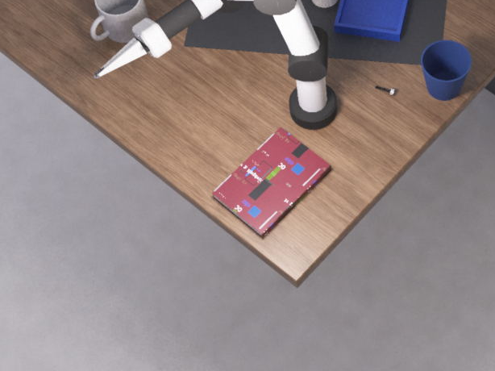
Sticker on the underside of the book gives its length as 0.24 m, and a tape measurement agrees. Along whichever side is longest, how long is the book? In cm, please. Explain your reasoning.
Real size ≈ 24.0 cm (from the question)
Answer: 24.0 cm
